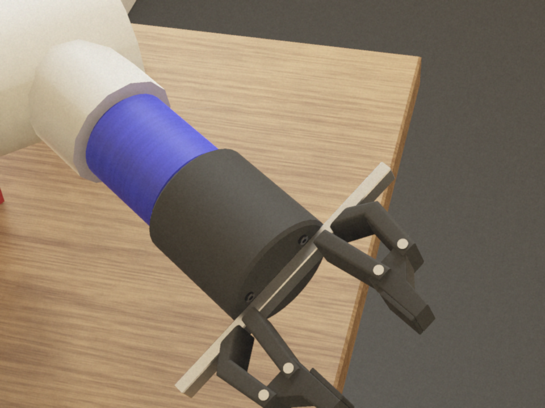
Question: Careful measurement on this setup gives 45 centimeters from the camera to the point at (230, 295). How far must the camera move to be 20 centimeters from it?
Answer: 25 centimeters

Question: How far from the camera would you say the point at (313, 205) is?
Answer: 68.8 centimeters

